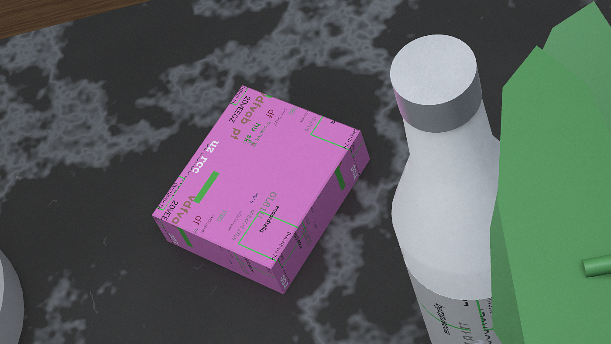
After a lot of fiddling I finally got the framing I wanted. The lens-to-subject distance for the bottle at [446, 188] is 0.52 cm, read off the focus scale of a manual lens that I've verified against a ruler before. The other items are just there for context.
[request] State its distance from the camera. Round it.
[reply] I think there's been a mix-up: it looks like 0.52 meters, not 0.52 cm.
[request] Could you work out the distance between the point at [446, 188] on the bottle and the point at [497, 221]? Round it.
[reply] About 0.13 meters
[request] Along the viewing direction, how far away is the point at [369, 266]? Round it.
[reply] About 0.71 meters
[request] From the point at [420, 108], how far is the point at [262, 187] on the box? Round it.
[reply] About 0.25 meters
